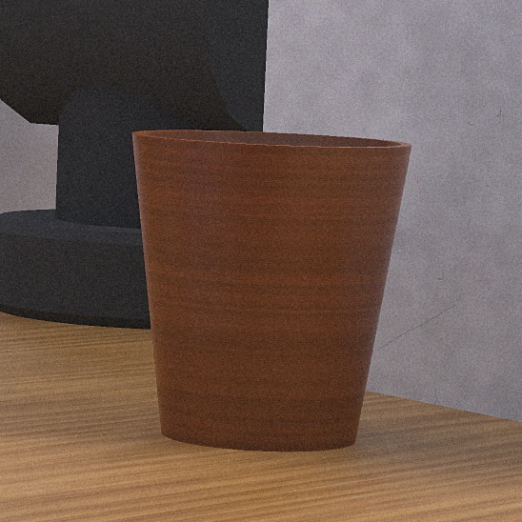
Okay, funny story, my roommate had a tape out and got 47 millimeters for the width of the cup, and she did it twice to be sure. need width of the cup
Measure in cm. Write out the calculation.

Physical size = 4.7 cm (your figure)
There's nothing to calculate: the width is 4.7 cm.
